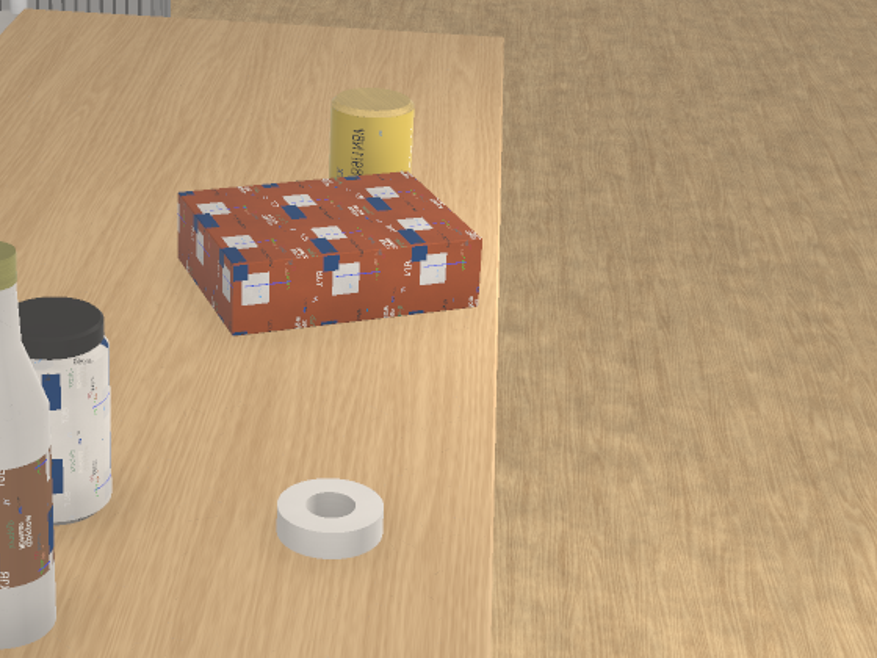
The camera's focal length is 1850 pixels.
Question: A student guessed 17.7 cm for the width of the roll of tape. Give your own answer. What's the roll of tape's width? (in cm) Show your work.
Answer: Distance from the camera ~ 115.3 cm
Endpoints: (277, 518), (382, 518)
Span in pixels = 382 - 277 = 105 px
Actual span = distance from the camera * span in pixels / focal length = 115.3 * 105 / 1850 = 6.5 cm
